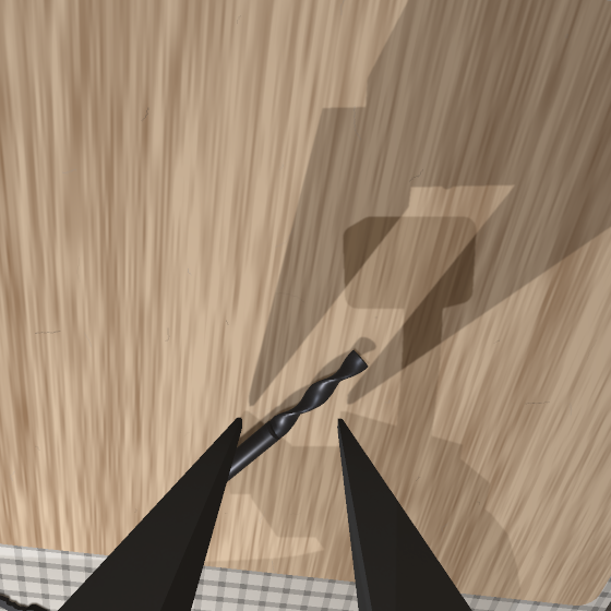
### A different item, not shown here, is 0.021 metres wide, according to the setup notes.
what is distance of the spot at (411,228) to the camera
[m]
0.142

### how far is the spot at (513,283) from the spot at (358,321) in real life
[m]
0.082

